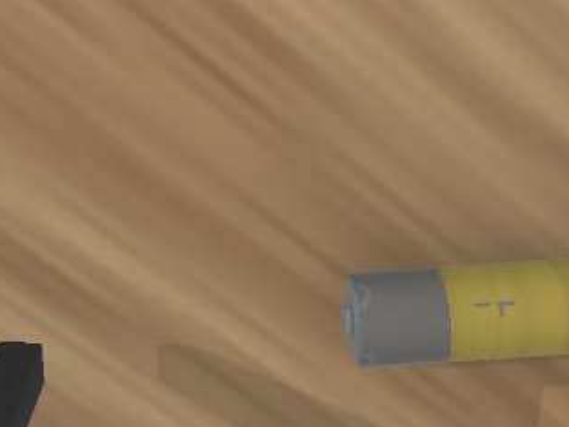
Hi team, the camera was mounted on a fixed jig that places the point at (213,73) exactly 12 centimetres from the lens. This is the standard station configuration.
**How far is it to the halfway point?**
That would be 6 centimetres.

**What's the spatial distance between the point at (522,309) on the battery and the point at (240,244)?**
The point at (522,309) on the battery and the point at (240,244) are 4.5 centimetres apart.

